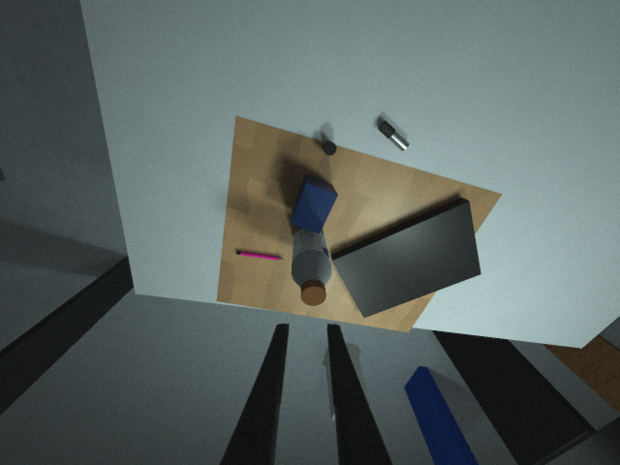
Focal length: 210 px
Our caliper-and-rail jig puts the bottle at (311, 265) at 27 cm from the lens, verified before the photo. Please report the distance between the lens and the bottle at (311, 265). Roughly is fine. 27 cm
